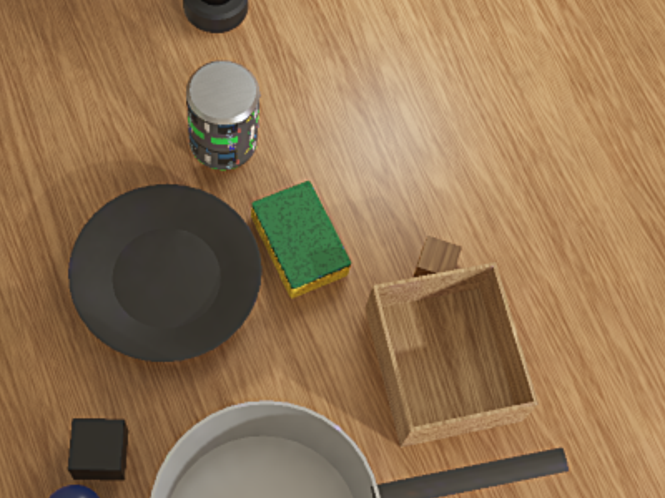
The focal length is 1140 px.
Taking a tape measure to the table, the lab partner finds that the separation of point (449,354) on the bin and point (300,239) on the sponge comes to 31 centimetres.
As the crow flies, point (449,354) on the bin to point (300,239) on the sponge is 31 centimetres.
